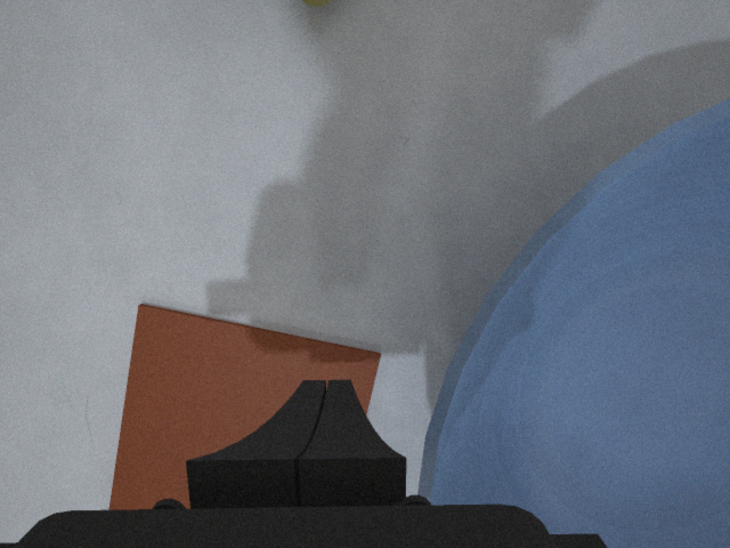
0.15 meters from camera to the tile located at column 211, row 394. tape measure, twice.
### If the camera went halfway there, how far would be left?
That comes to 0.075 meters.

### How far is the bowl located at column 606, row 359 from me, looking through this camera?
It's 0.15 meters away.

